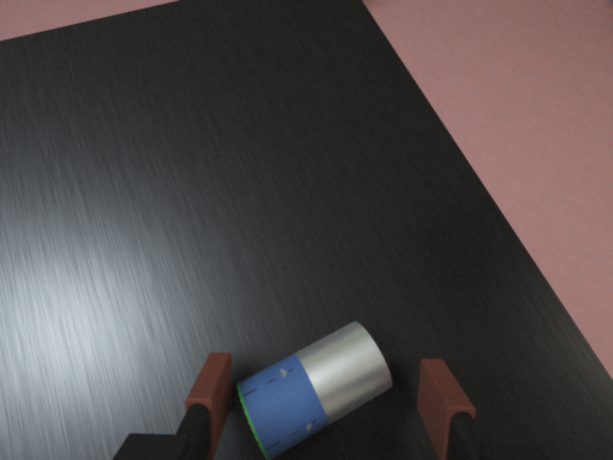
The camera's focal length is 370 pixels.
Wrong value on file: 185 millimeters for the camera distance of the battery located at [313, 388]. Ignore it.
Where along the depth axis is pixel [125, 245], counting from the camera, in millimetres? 200
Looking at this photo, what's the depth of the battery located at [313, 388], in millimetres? 151
